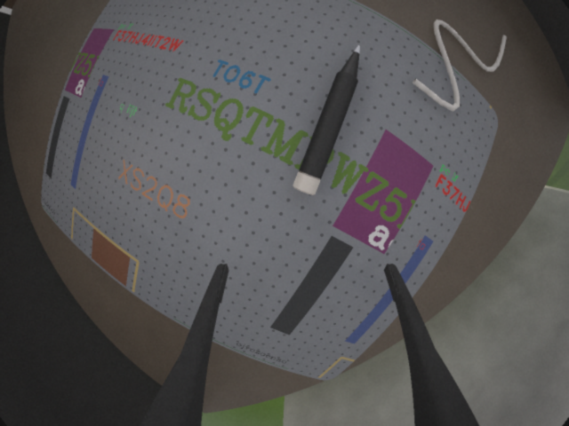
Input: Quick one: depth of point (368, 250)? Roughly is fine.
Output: 19 centimetres
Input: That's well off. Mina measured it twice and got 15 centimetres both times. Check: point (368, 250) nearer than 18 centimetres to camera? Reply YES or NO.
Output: YES
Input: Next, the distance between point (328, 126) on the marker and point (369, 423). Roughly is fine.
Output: 44 centimetres
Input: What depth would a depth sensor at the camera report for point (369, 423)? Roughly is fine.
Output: 23 centimetres
